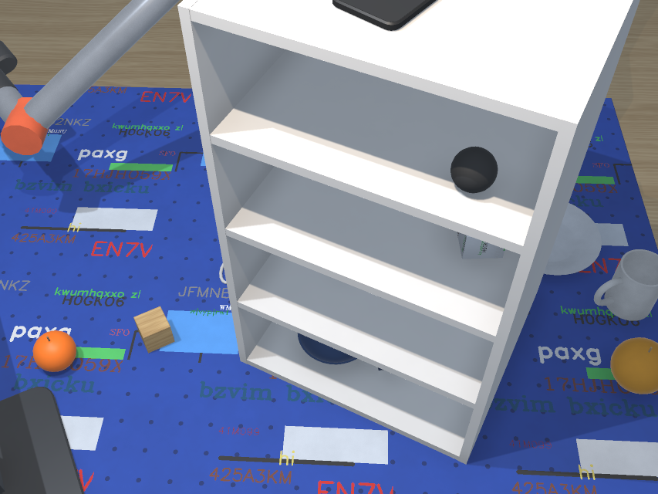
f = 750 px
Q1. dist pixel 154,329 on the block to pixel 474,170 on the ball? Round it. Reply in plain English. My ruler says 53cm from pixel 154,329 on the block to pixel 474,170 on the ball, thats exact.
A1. Between pixel 154,329 on the block and pixel 474,170 on the ball, the distance is 53cm.

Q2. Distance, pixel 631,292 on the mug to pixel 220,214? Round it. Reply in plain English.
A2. A straight line from pixel 631,292 on the mug to pixel 220,214 would be 56cm long.

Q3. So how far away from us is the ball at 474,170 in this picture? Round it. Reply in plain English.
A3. Measured from the camera, the ball at 474,170 is 60cm away.

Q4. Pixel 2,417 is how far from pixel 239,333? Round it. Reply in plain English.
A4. A straight line from pixel 239,333 to pixel 2,417 would be 31cm long.

